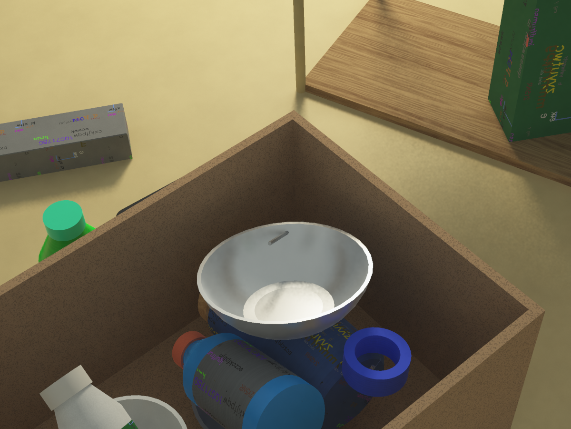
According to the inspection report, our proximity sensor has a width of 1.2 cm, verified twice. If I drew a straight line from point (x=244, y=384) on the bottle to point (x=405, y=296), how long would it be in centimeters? 18
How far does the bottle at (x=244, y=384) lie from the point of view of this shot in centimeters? 65
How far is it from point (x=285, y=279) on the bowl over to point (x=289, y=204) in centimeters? 11
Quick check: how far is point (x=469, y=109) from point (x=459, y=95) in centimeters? 2
